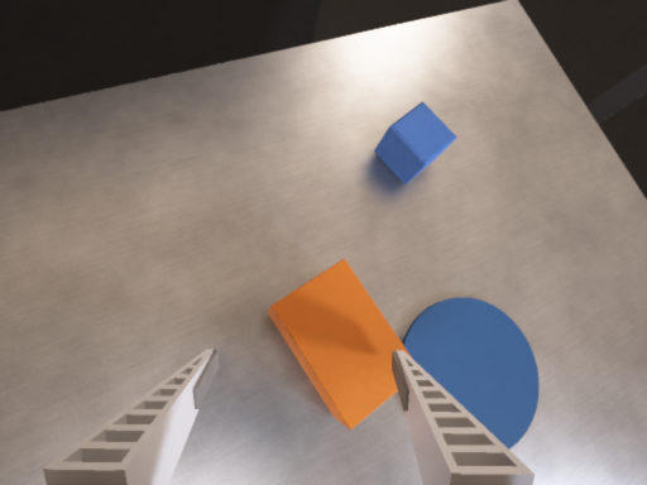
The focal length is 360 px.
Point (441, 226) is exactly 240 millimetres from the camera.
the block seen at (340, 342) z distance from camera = 171 millimetres
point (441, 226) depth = 240 millimetres
